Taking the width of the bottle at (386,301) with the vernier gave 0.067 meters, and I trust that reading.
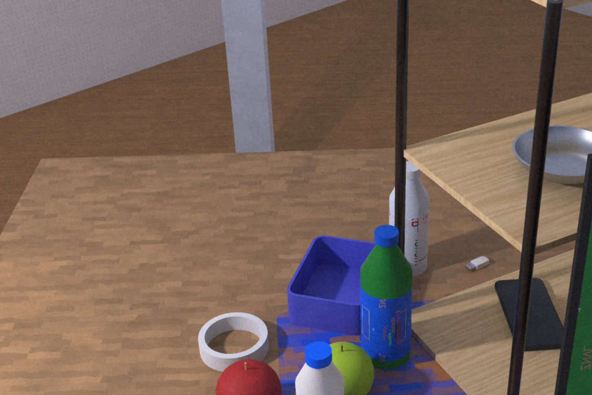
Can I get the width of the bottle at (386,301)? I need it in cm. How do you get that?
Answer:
Actual span = 6.7 cm (from the question)
Answer: 6.7 cm
